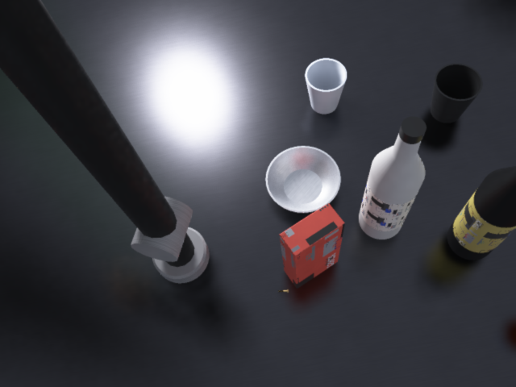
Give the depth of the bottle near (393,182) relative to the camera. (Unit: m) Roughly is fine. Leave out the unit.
0.69
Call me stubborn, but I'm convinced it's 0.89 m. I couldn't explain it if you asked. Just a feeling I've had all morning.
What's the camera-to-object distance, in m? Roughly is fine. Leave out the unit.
0.69
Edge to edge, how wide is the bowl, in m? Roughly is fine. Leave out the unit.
0.13
